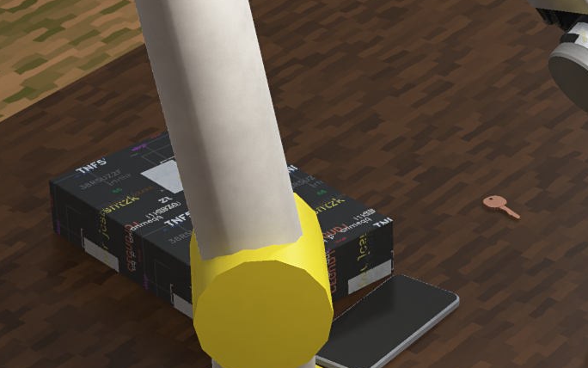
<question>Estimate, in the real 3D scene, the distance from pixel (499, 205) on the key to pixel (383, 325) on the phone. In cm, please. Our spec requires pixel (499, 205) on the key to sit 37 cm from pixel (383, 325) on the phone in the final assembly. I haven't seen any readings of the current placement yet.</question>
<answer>24</answer>
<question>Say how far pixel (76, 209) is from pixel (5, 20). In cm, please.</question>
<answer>263</answer>
